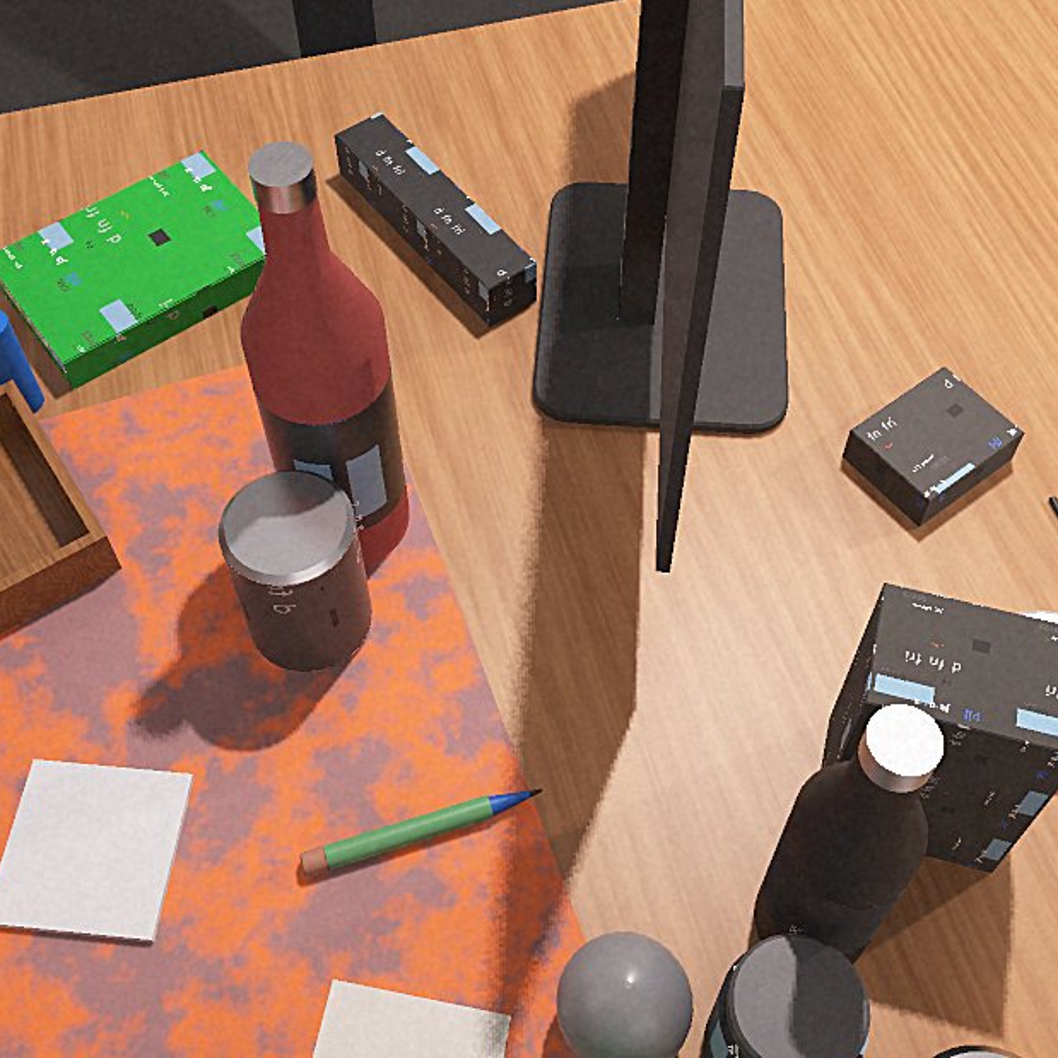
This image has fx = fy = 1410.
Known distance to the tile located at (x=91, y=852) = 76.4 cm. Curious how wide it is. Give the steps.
Depth ≈ 76.4 cm, as given
Edge pixels: (11, 831), (169, 869)
Span in the image = √((169 - 11)² + (869 - 831)²) = 163 px
Actual span = depth · span in the image / focal length = 76.4 · 163 / 1410 = 8.8 cm
